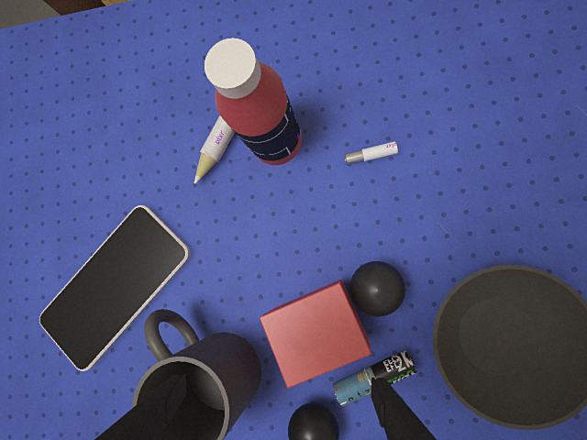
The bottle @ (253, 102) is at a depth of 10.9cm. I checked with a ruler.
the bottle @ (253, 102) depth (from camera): 10.9cm.
